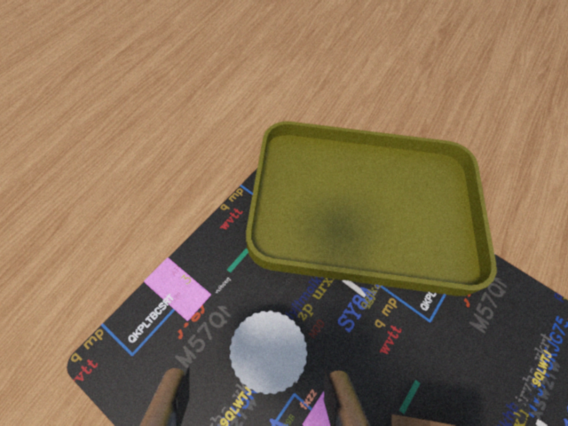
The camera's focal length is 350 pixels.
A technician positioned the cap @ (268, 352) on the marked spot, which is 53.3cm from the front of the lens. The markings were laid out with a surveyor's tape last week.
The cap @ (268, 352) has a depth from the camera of 53.3cm.
